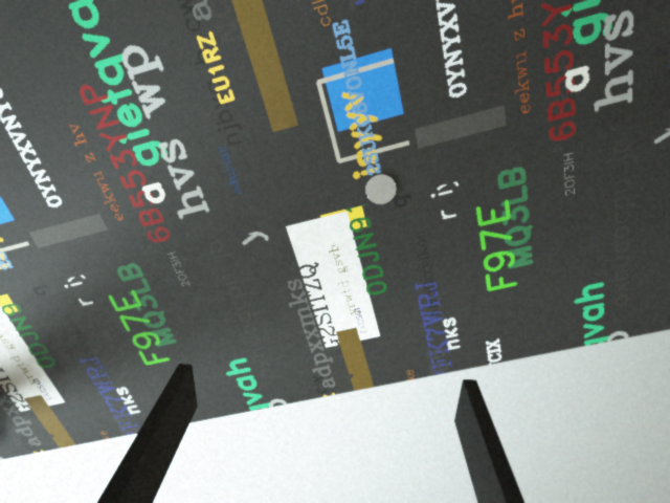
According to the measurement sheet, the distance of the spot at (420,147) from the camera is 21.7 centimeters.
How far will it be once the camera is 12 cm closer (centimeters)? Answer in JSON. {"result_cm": 9.7}
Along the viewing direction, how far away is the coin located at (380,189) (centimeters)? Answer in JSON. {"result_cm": 22.4}
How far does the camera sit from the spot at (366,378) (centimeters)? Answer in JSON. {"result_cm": 27.8}
